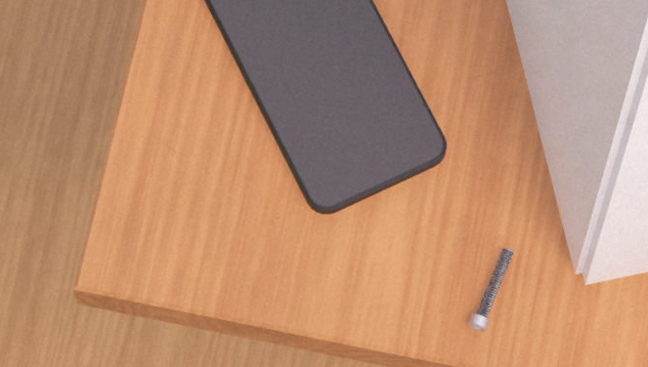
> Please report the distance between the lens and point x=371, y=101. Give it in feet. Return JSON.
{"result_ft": 4.7}
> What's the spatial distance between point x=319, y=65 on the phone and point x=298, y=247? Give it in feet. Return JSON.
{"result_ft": 0.3}
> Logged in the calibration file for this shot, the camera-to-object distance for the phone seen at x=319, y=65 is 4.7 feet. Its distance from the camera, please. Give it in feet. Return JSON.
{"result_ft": 4.7}
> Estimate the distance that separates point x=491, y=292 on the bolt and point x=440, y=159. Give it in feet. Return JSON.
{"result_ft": 0.2}
